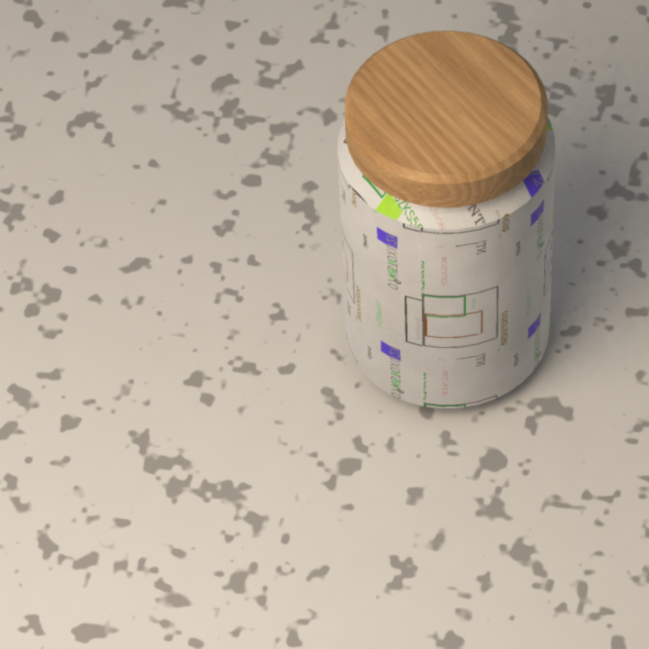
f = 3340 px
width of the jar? 2.6 inches.
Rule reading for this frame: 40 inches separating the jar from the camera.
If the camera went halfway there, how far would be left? 20 inches.
